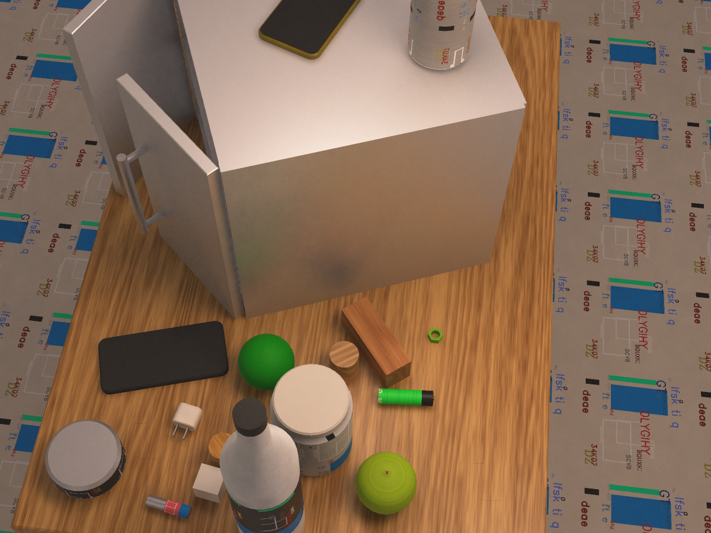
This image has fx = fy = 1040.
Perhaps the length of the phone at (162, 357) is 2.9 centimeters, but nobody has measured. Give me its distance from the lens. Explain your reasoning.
Real span ≈ 15.2 cm
Opposite edges: (99, 367), (226, 347)
Apparent span = sqrt((226 - 99)^2 + (367 - 347)^2) = 129 px
Distance from the camera = focal length * real span / apparent span = 1040 * 15.2 / 129 = 122.5 cm
